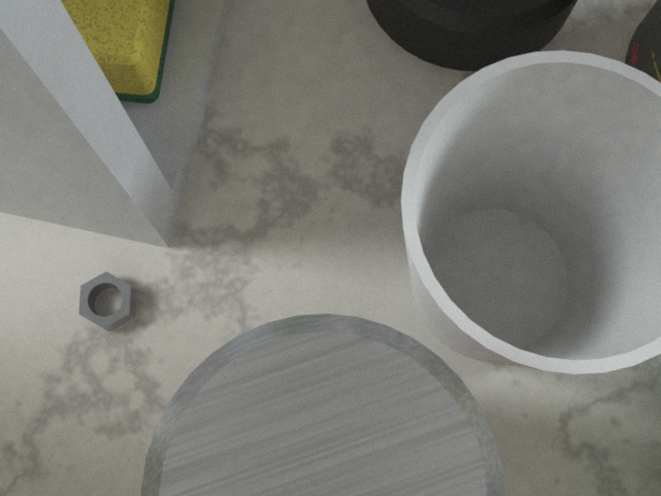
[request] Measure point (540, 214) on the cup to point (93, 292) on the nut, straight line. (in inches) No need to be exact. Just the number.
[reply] 6
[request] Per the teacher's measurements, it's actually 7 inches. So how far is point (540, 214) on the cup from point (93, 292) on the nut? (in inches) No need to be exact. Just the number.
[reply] 7
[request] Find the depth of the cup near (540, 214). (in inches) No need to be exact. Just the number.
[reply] 13
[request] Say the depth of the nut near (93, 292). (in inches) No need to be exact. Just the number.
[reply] 13
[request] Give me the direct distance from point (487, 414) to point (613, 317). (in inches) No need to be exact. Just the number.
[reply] 3
